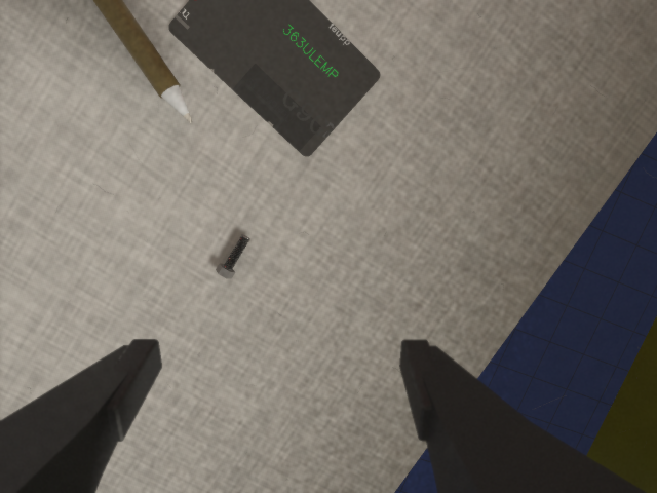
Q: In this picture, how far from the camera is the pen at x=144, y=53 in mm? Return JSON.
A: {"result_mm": 196}
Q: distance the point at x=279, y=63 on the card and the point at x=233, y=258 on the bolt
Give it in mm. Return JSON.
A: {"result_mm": 94}
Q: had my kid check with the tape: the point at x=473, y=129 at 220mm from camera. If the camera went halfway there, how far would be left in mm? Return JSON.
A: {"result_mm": 110}
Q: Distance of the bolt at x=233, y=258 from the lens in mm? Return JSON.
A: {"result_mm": 214}
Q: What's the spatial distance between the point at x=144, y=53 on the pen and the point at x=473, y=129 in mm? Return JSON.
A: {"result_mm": 153}
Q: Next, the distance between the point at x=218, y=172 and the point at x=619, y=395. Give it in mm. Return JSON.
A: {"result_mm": 578}
